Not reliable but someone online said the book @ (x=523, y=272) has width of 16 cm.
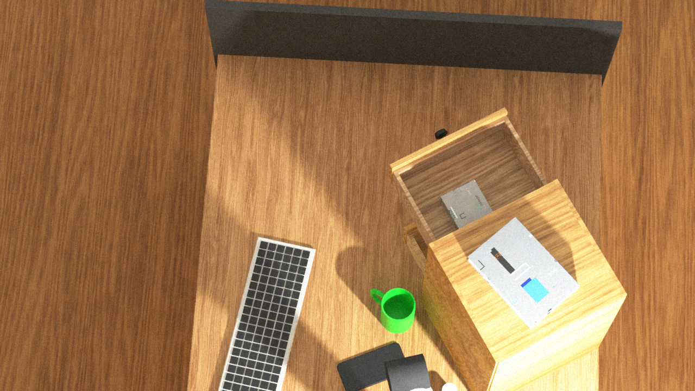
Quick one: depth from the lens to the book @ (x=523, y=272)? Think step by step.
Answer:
Actual span ~ 12.9 cm
Edge pixels: (499, 294), (546, 250)
Span in pixels = sqrt((546 - 499)**2 + (294 - 250)**2) = 64 px
Focal length ~ 1710 px
Distance = focal length * actual span / span in pixels = 1710 * 12.9 / 64 = 344.7 cm
